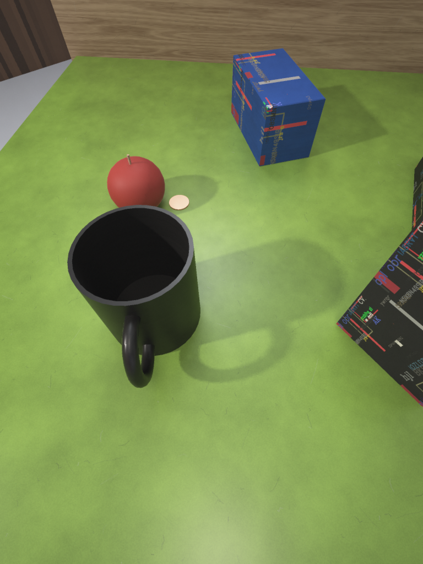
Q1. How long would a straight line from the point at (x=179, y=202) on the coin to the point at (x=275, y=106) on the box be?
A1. I'd say 0.144m.

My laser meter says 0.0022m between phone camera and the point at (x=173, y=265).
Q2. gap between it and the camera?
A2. I think there's been a mix-up: it looks like 0.278m, not 0.0022m.

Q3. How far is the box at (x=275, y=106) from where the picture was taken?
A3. Around 0.325m.

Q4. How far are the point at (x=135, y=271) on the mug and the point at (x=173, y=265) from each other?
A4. Roughly 0.037m.

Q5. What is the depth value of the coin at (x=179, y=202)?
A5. Close to 0.353m.

